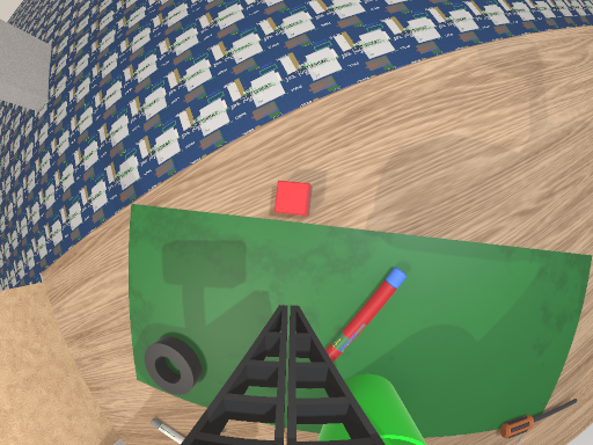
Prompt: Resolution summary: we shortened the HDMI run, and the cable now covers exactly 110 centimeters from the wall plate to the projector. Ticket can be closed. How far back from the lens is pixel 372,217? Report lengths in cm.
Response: 21.3 centimeters

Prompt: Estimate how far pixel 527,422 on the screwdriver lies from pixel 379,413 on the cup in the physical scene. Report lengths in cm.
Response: 22.7 centimeters

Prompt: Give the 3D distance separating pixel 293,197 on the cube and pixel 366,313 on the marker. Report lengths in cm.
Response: 10.6 centimeters

